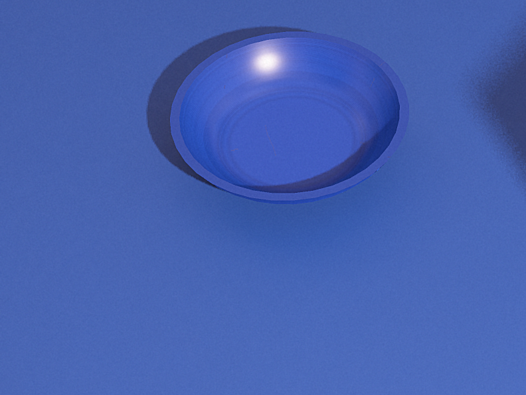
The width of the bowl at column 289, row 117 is 3 inches.
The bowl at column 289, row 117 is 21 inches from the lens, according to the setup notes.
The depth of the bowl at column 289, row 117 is 21 inches.
